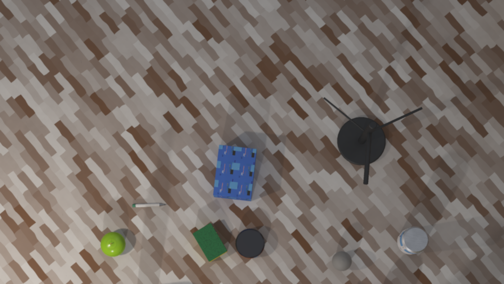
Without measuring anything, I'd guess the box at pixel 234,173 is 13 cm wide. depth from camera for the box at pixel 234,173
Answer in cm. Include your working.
Physical span ≈ 10.9 cm
Opposite edges: (216, 170), (254, 175)
Span in pixels = √((254 - 216)² + (175 - 170)²) = 38 px
Focal length ≈ 960 px
Depth = focal length · physical span / span in pixels = 960 · 10.9 / 38 = 275.4 cm
